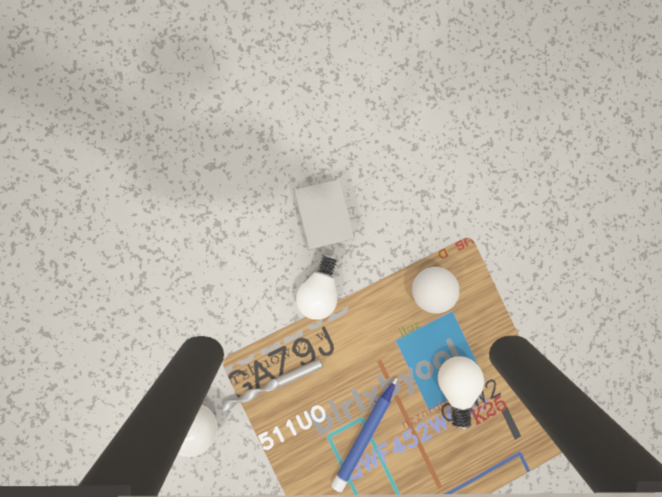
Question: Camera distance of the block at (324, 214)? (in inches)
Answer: About 14.4 inches

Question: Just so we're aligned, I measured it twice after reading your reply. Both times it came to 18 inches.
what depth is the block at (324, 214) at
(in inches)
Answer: 18 inches

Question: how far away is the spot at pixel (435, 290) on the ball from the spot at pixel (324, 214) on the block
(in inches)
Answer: About 5.4 inches

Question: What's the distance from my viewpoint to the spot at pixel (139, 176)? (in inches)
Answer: About 18.6 inches

